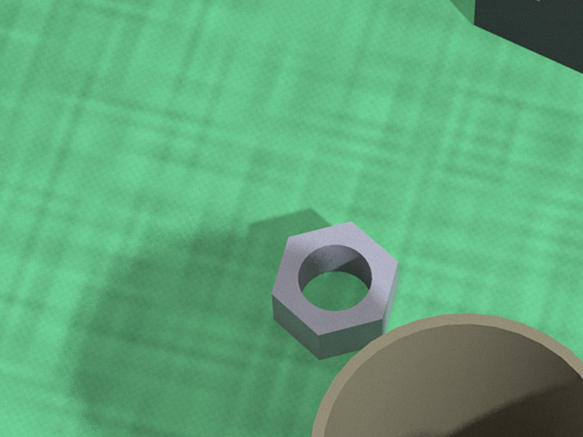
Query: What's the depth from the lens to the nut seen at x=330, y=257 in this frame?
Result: 78.3 cm.
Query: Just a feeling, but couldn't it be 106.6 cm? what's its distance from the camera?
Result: 78.3 cm.
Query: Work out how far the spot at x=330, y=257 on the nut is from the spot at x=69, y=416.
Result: 8.7 cm.
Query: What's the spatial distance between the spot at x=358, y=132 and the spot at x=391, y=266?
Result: 5.7 cm.
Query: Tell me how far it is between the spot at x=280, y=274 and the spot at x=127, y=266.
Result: 4.9 cm.
